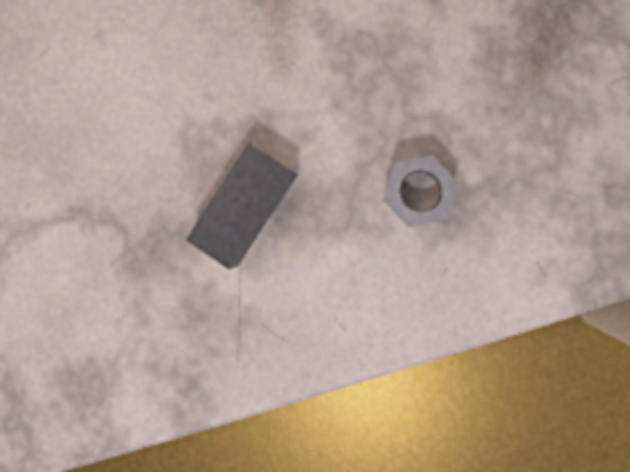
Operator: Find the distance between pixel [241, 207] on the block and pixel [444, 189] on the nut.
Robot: Approximately 3.1 inches.
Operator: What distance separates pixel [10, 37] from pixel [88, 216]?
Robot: Looks like 4.1 inches.
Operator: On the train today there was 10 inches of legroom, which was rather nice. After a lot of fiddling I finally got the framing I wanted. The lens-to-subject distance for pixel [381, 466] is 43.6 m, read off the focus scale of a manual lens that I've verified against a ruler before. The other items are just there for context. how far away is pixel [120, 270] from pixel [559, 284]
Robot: 7.5 inches or so.
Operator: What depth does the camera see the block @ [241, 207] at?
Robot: Estimated at 9.4 inches.
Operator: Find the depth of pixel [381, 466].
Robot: 43.6 m can't be right. It looks like about 43.6 inches.
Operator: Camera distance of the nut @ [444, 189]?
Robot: That's 9.1 inches.
